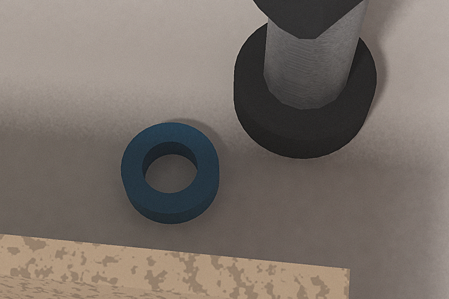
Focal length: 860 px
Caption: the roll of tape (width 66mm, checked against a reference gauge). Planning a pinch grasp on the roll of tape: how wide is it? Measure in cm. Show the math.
Physical span ≈ 6.6 cm (from the question)
No estimate is needed, so the answer is 6.6 cm.
